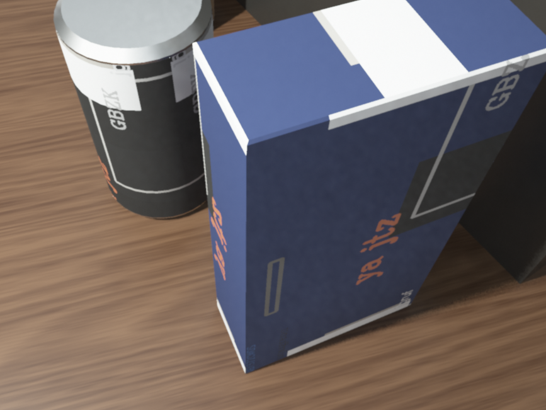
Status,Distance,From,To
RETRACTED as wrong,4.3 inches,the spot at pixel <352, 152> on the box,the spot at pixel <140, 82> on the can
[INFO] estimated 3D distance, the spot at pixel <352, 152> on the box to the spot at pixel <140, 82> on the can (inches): 4.5
